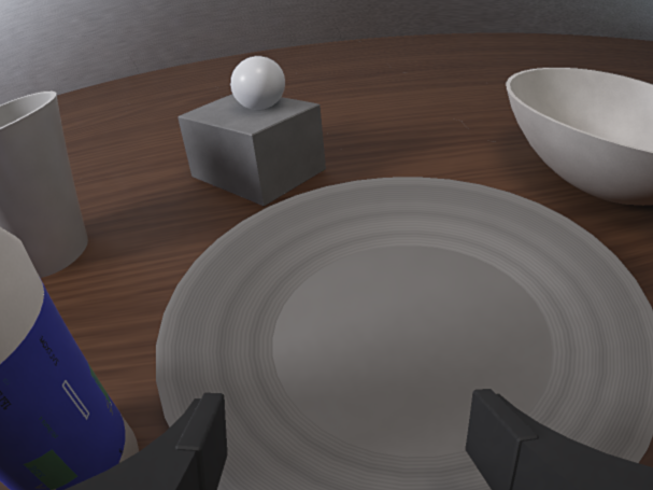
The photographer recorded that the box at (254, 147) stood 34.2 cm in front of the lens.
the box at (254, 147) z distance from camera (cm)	34.2
